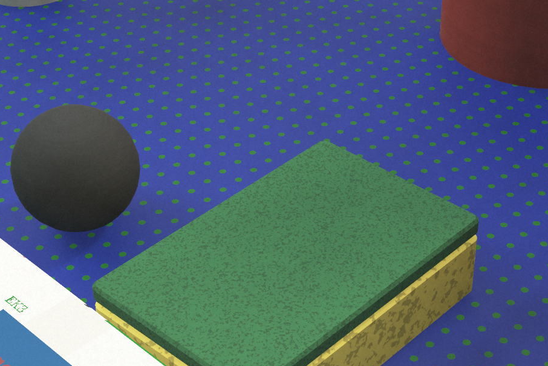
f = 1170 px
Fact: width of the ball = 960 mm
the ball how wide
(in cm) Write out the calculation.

960 mm can't be right, so I'll go by the picture.
Distance from the camera ≈ 39.0 cm
Endpoints: (29, 122), (120, 213)
Apparent size = √((120 - 29)² + (213 - 122)²) = 129 px
Actual size = distance from the camera × apparent size / focal length = 39.0 × 129 / 1170 = 4.3 cm
